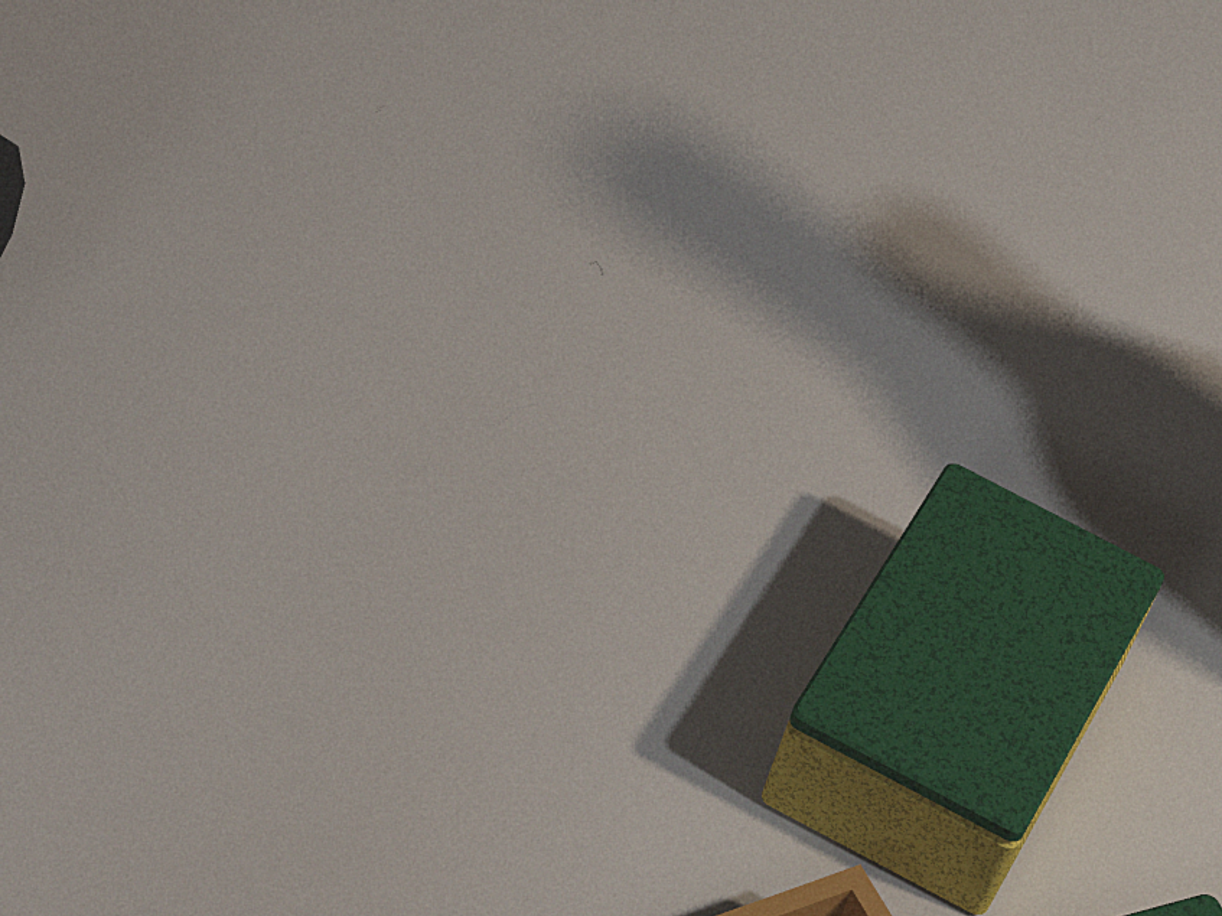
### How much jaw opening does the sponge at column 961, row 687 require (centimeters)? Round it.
7

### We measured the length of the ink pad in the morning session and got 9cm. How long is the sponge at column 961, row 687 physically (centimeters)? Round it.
11

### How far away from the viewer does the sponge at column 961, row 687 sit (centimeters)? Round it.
89

